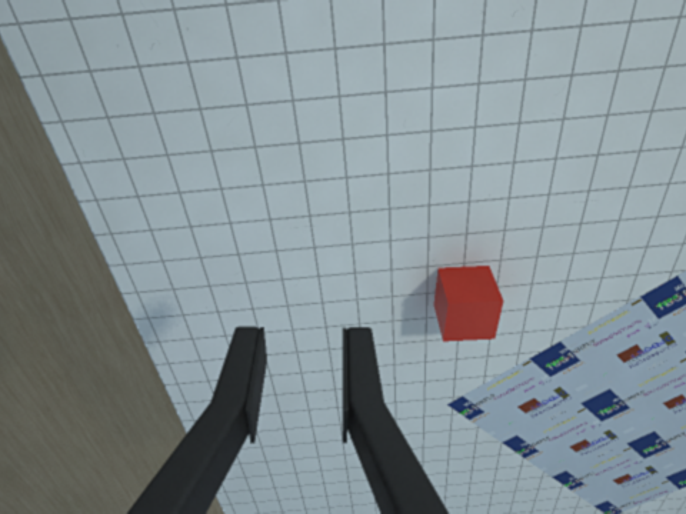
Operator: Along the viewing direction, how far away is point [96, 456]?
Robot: 192.9 cm.
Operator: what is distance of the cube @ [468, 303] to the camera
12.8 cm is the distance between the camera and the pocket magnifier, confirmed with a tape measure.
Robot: 31.2 cm.
